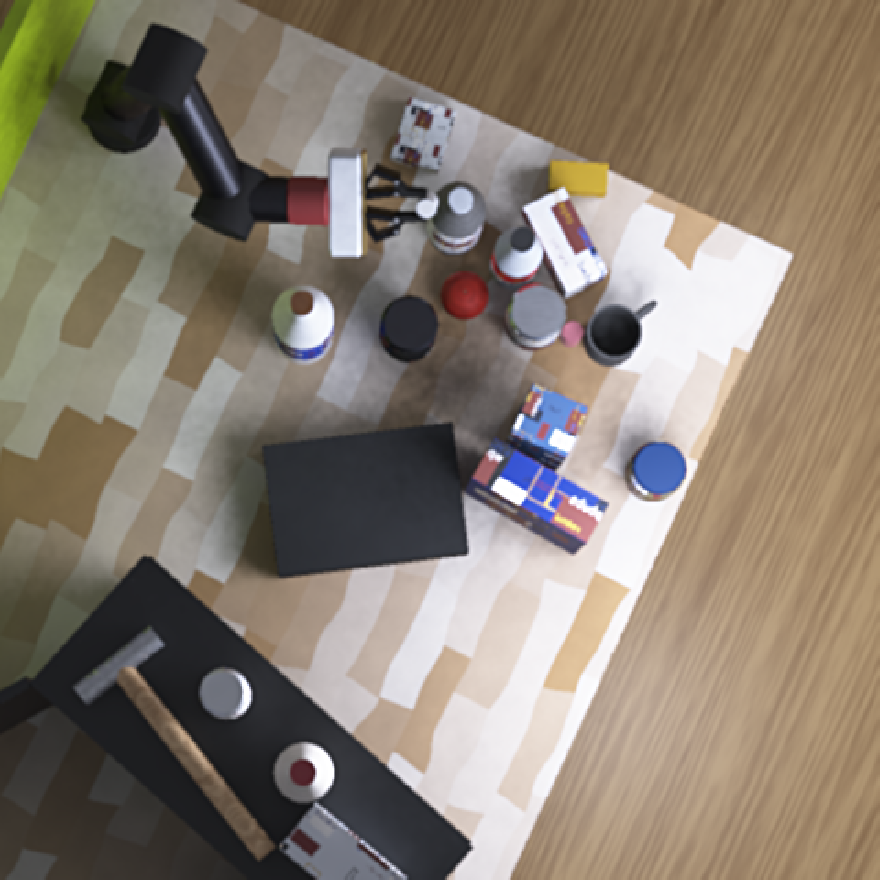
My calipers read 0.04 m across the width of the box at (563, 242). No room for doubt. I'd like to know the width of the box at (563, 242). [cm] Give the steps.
Real size ≈ 4.0 cm (your figure)
So the width is 4.0 cm.
